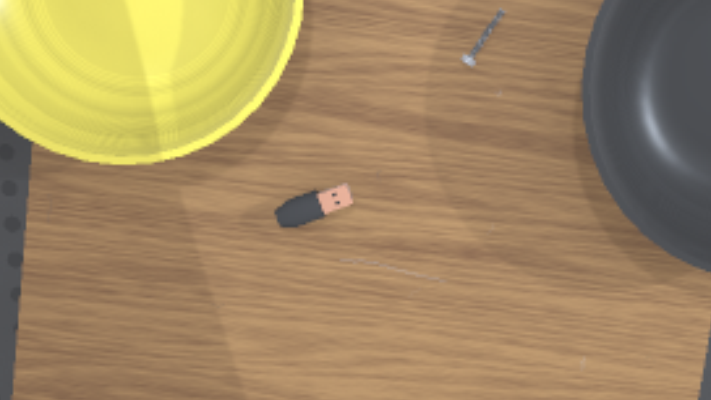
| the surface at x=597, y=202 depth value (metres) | 0.414 |
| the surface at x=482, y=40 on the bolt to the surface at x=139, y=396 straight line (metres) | 0.197 |
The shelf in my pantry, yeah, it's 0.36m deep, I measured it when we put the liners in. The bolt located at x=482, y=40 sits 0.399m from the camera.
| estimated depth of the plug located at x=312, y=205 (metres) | 0.403 |
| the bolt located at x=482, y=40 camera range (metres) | 0.399 |
